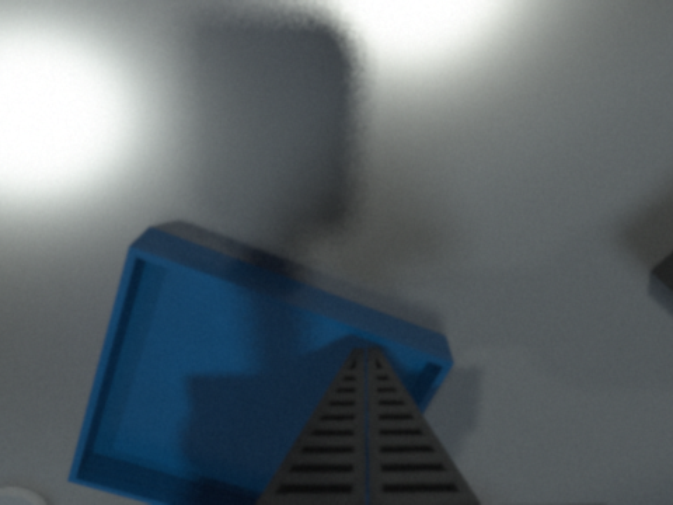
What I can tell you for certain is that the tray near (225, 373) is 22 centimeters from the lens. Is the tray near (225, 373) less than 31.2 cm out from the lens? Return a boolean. True
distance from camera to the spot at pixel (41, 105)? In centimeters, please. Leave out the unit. 18
